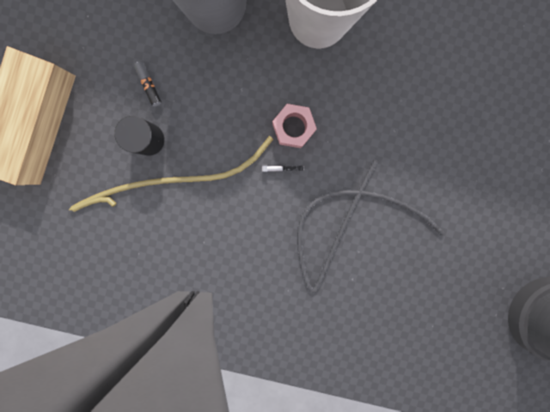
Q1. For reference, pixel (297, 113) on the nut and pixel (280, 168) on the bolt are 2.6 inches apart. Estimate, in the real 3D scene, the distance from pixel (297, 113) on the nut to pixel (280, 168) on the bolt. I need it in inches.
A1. 2.6 inches

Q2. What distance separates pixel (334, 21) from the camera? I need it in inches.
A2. 11.9 inches

